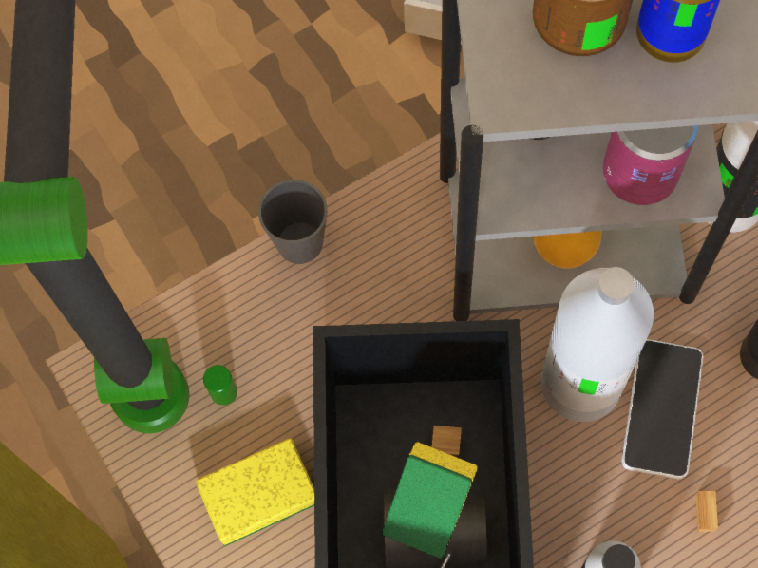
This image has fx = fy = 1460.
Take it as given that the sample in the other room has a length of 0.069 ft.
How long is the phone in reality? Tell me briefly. It's 0.5 ft long.
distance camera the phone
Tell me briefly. About 5.1 ft from the camera.
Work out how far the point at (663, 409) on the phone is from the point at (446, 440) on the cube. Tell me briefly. 0.8 ft
